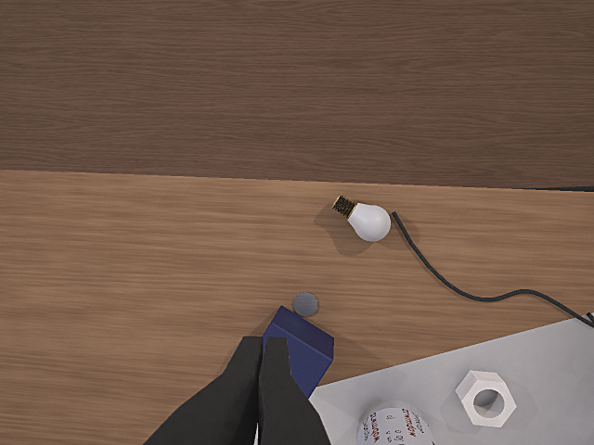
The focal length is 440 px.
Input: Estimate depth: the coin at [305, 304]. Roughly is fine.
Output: Approximately 39 centimeters.
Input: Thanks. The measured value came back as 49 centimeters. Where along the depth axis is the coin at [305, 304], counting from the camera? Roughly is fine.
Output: 49 centimeters.
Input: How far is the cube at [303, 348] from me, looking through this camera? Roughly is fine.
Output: Approximately 42 centimeters.
